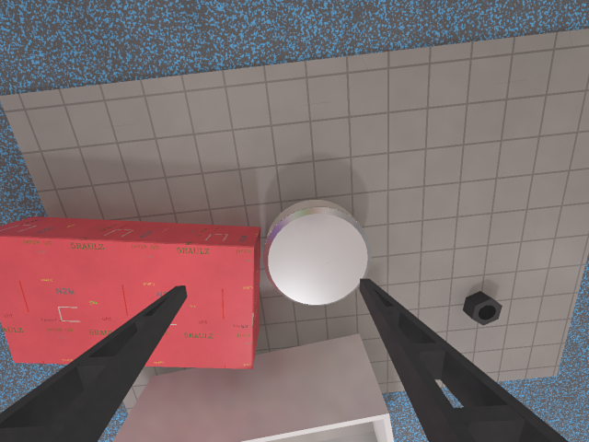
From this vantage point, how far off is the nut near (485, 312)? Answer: Approximately 24 centimetres.
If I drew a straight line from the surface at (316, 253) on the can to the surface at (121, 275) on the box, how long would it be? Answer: Approximately 14 centimetres.
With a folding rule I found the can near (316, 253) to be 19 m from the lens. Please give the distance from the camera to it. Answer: It looks closer to 19 centimetres, so I'd double-check that 19 m.
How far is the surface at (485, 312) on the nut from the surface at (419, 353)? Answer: 23 centimetres or so.
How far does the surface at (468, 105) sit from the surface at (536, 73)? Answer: Straight line: 5 centimetres.
